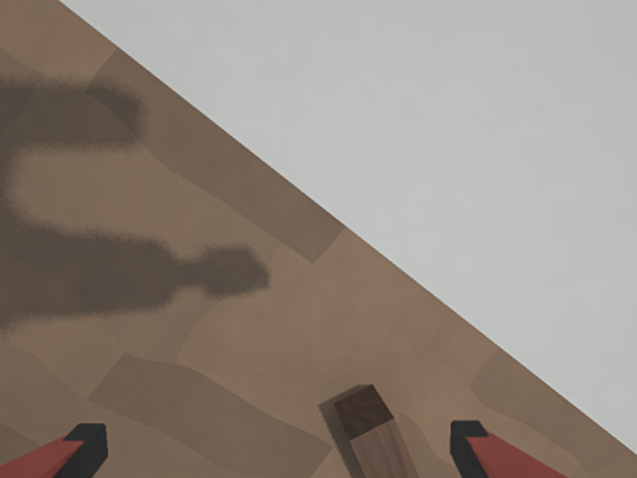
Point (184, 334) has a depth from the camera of 222 mm.
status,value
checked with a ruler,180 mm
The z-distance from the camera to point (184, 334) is 180 mm.
